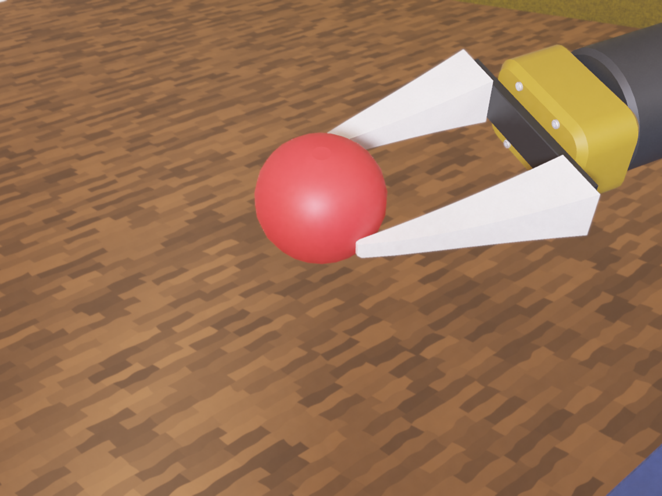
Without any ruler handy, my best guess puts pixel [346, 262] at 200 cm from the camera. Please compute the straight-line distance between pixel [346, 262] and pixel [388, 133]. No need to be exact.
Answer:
153 cm
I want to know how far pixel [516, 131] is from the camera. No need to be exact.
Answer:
53 cm
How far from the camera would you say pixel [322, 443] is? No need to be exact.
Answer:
153 cm
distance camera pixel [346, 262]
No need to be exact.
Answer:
205 cm
